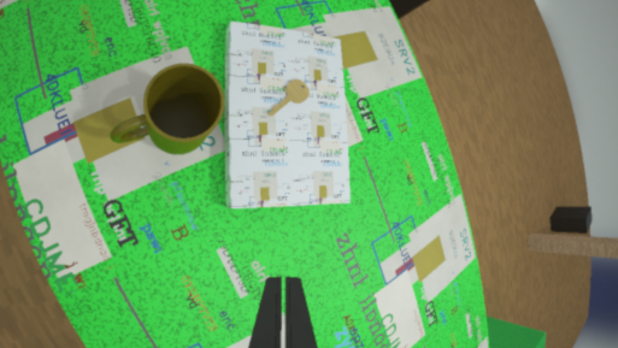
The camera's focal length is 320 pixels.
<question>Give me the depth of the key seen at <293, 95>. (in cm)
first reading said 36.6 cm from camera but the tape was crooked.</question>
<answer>35.5 cm</answer>
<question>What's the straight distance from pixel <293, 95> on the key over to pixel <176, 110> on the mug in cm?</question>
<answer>13.1 cm</answer>
